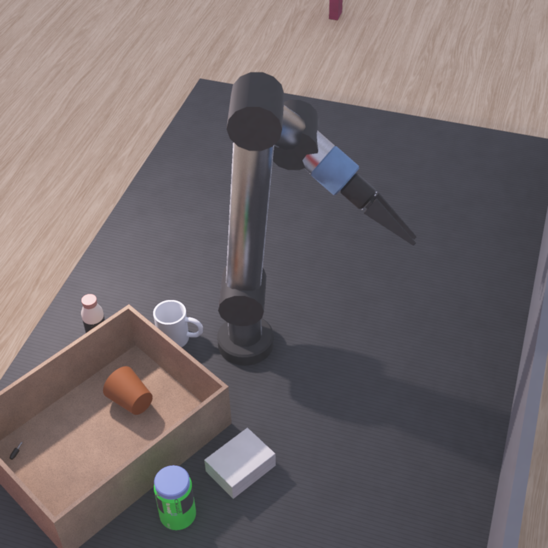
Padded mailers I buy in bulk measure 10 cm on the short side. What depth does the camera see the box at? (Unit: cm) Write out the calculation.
Real size ≈ 11.4 cm
Endpoints: (216, 481), (264, 443)
Size in pixels = √((264 − 216)² + (481 − 443)²) = 61 px
Focal length ≈ 920 px
Depth = focal length × real size / size in pixels = 920 × 11.4 / 61 = 171.9 cm
